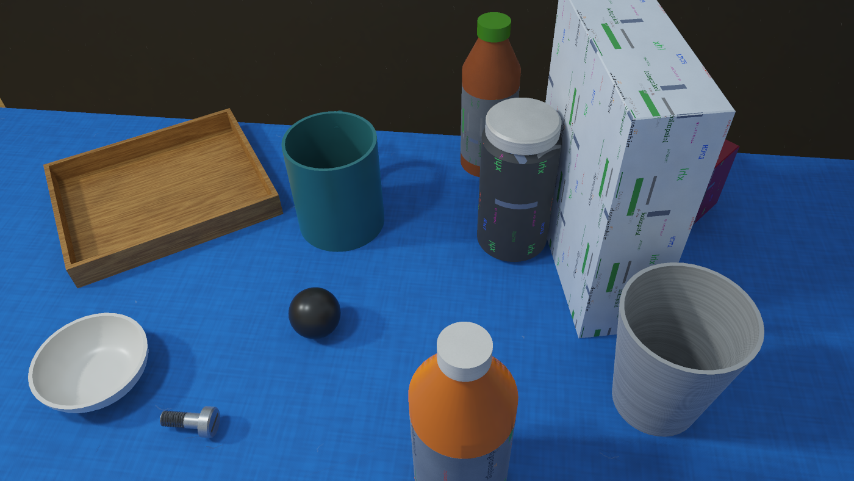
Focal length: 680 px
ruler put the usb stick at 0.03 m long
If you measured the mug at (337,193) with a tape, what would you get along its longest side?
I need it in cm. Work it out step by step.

Distance from the camera ≈ 62.5 cm
Endpoints: (326, 111), (339, 251)
Apparent size = sqrt((339 - 326)^2 + (251 - 111)^2) = 141 px
True size = distance from the camera * apparent size / focal length = 62.5 * 141 / 680 = 13.0 cm
